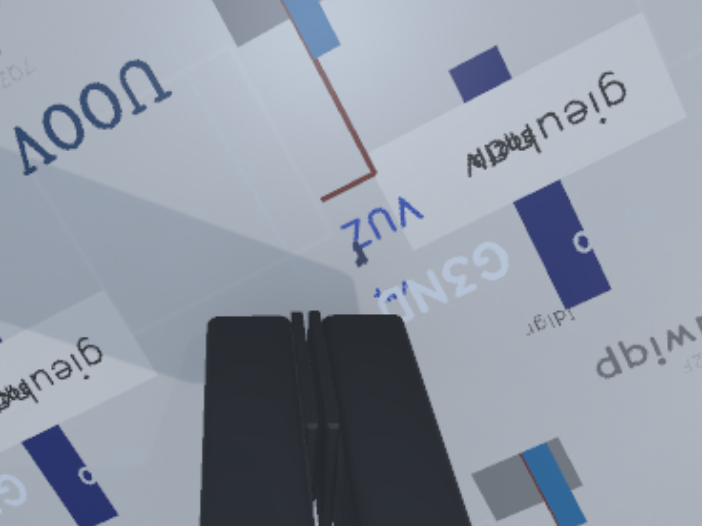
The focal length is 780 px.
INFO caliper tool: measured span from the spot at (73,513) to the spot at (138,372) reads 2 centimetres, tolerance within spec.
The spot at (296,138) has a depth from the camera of 8 centimetres.
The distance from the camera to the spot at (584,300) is 8 centimetres.
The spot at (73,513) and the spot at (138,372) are 2 centimetres apart.
